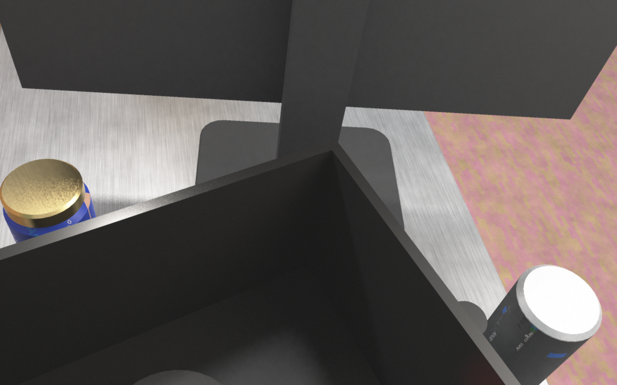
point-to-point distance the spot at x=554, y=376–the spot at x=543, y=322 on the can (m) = 1.19
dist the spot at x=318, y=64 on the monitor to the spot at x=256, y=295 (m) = 0.22
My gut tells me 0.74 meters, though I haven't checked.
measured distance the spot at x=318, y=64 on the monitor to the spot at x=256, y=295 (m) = 0.22
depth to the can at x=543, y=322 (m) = 0.44
